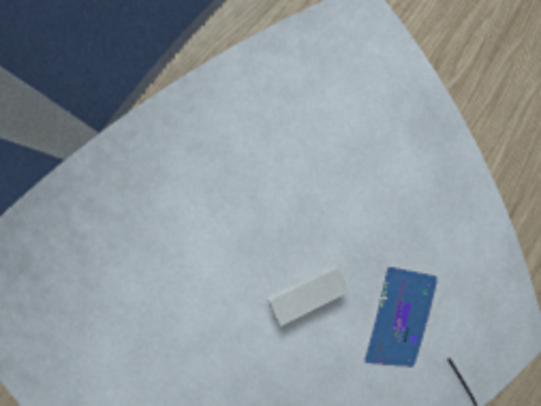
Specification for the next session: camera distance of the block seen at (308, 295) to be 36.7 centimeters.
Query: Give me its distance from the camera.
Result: The camera is 28 centimeters from the block seen at (308, 295).
